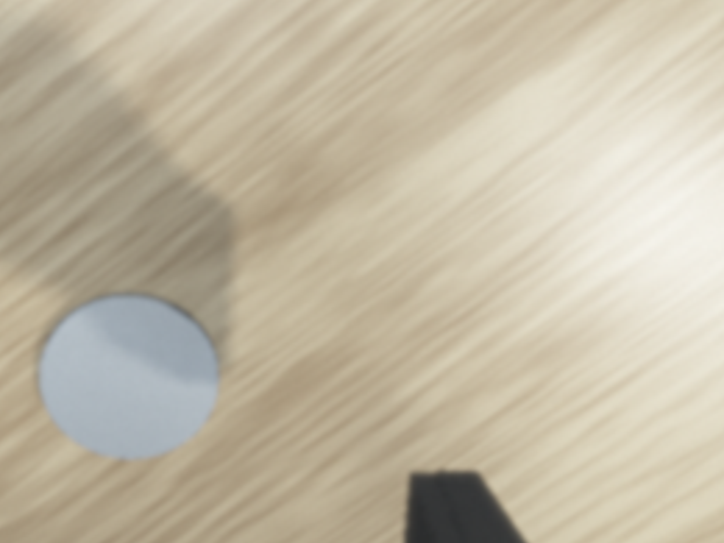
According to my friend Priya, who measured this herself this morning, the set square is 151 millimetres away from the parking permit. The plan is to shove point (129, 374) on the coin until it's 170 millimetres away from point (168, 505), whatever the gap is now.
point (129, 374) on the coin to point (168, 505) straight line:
23 millimetres
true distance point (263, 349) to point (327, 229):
19 millimetres
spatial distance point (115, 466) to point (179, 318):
26 millimetres
